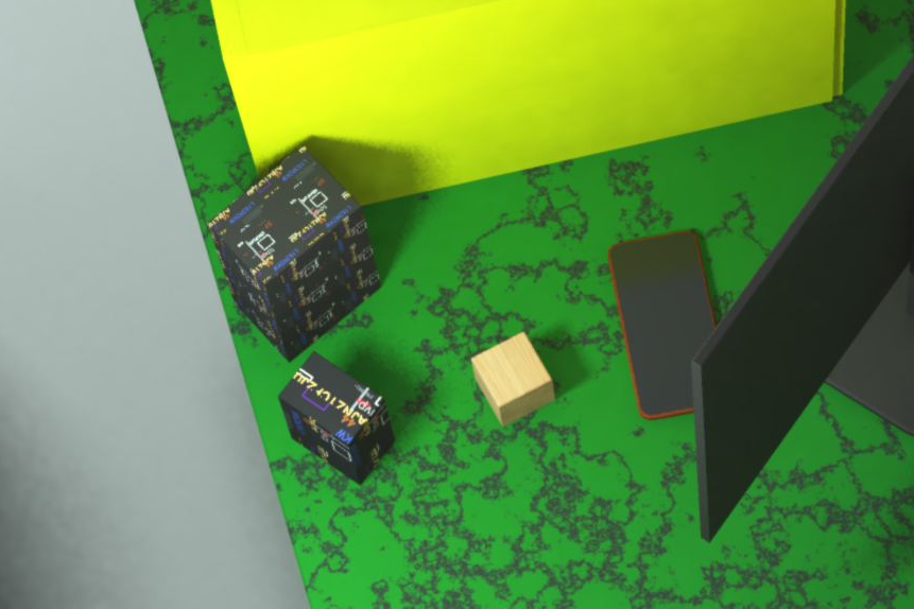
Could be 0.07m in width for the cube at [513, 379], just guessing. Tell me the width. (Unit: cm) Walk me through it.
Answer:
Distance from the camera ≈ 310.8 cm
Opposite edges: (484, 393), (542, 364)
Size in the image = sqrt((542 - 484)^2 + (393 - 364)^2) = 65 px
Focal length ≈ 4010 px
True size = distance from the camera * size in the image / focal length = 310.8 * 65 / 4010 = 5.0 cm
